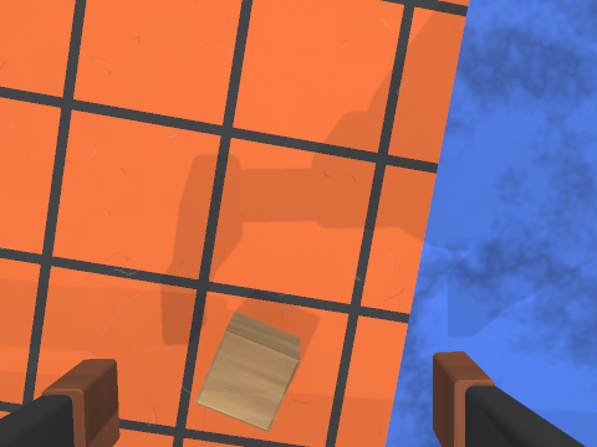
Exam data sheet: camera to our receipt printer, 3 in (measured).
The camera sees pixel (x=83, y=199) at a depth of 8 in.
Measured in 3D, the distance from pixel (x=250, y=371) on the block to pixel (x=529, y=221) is 5 in.
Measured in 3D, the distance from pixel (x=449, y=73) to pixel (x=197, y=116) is 4 in.
